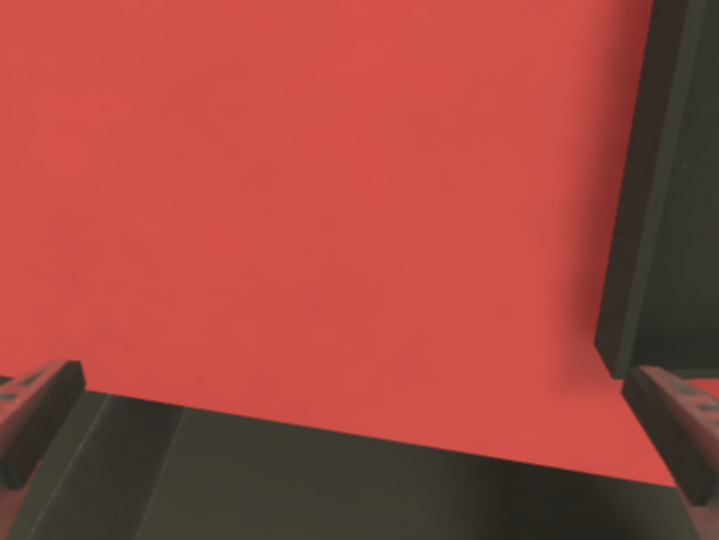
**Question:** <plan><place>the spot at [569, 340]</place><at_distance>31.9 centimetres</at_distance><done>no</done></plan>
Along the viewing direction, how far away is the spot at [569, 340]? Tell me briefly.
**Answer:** I'd estimate 25.4 centimetres.

